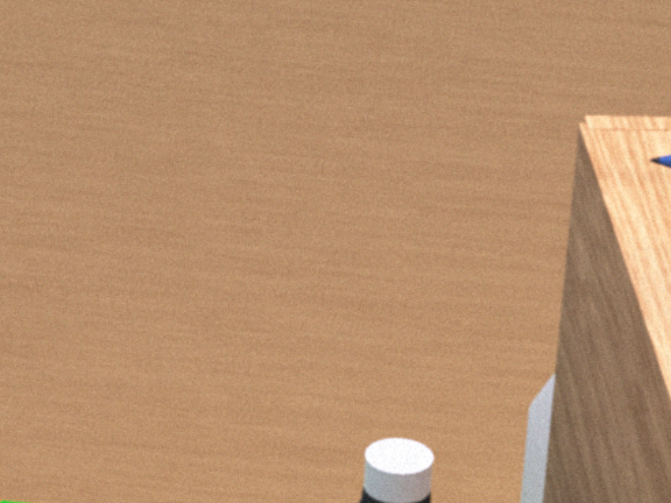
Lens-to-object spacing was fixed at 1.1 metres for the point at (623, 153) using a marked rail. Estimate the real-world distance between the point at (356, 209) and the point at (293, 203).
0.06 metres

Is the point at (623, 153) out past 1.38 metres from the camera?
No

